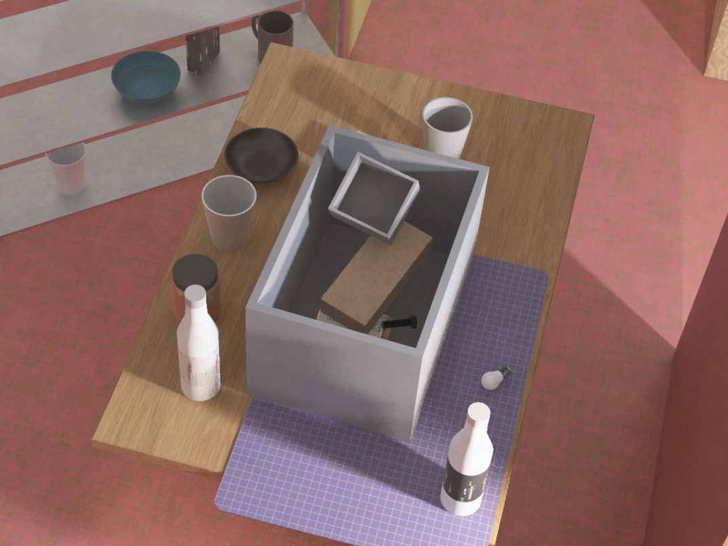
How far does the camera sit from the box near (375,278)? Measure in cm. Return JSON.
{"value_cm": 222}
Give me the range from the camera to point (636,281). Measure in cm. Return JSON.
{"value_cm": 324}
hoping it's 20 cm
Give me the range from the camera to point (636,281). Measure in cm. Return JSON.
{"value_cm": 324}
